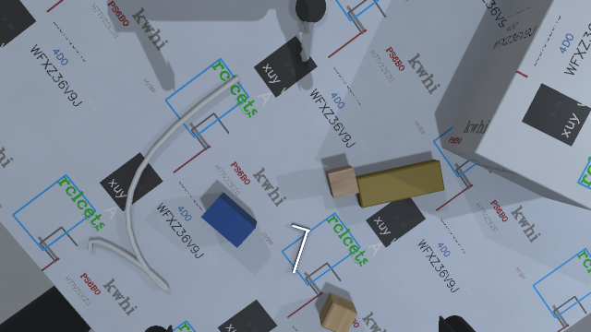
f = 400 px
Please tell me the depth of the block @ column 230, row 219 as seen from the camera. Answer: around 34.1 cm
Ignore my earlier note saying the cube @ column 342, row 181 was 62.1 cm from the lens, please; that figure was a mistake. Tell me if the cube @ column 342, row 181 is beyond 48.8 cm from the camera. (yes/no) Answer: no
